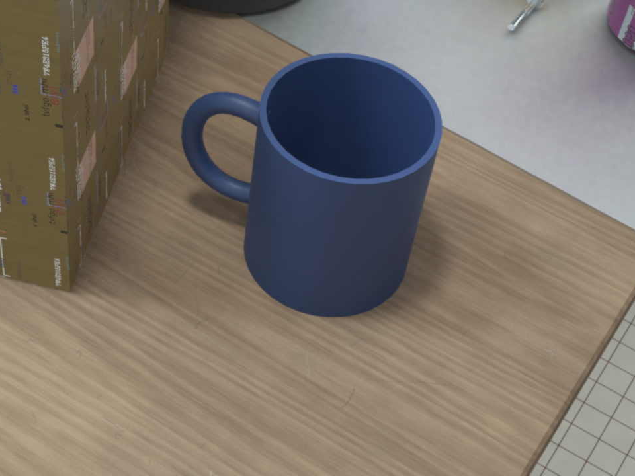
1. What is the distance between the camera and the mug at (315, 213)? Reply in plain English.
Roughly 56.1 cm.
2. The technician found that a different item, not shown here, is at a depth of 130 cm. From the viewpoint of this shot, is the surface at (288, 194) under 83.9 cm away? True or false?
True.
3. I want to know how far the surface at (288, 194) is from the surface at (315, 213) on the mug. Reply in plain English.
They're about 1.4 cm apart.
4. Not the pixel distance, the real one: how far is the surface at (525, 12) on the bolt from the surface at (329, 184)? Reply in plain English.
~26.4 cm
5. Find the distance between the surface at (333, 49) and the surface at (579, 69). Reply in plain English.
~13.9 cm
